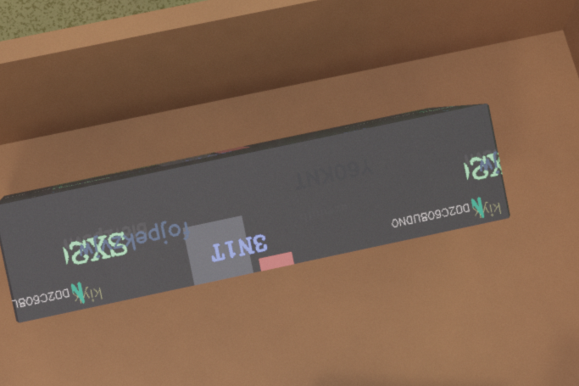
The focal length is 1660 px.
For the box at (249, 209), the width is 43 millimetres.
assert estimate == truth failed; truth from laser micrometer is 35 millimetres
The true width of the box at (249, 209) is 35 millimetres.
